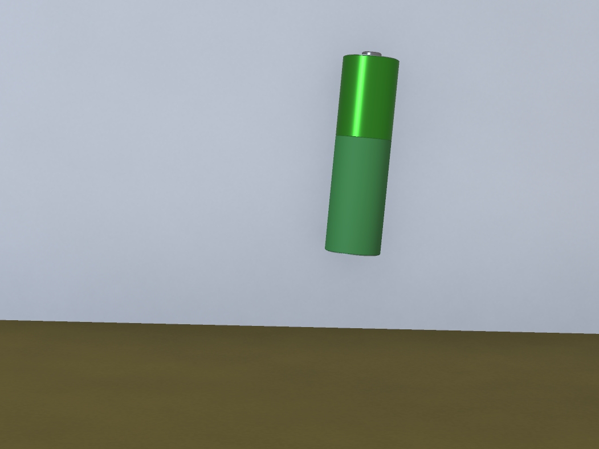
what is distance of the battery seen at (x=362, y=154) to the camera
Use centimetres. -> 25.1
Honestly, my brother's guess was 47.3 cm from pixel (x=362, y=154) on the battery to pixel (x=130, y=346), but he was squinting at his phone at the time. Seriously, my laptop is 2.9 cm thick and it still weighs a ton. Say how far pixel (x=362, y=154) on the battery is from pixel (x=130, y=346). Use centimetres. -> 7.4
